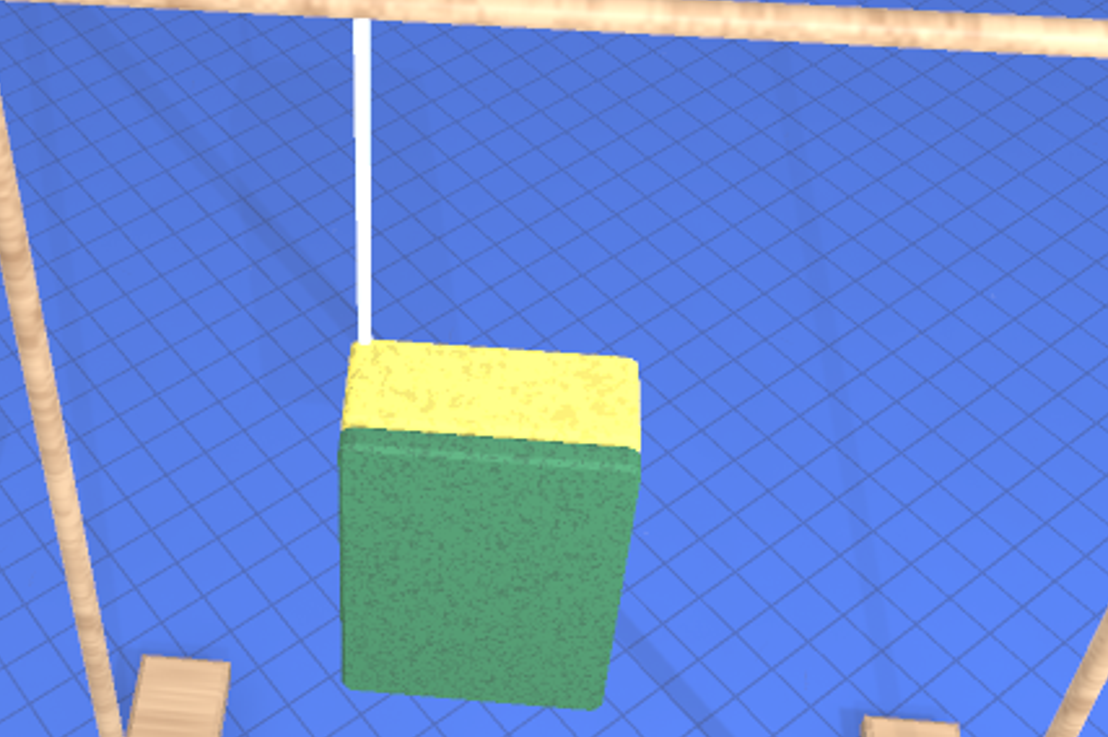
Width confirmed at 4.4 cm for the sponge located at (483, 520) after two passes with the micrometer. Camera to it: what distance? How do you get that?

Physical size = 4.4 cm (as stated)
Endpoints: (341, 514), (628, 535)
Size in the image = √((628 - 341)² + (535 - 514)²) = 288 px
Focal length ≈ 1810 px
Depth = focal length · physical size / size in the image = 1810 · 4.4 / 288 = 27.7 cm
